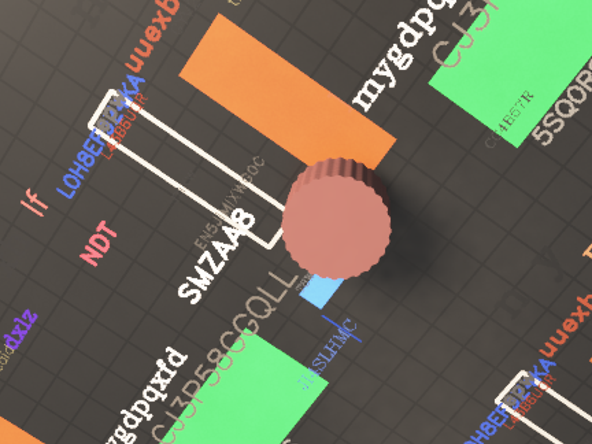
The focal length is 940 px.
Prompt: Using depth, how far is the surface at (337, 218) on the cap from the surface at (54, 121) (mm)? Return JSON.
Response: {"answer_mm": 106}

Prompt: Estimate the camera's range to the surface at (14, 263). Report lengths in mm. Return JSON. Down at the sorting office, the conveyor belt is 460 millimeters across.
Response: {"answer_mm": 344}

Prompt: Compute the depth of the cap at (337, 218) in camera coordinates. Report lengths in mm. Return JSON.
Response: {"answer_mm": 304}

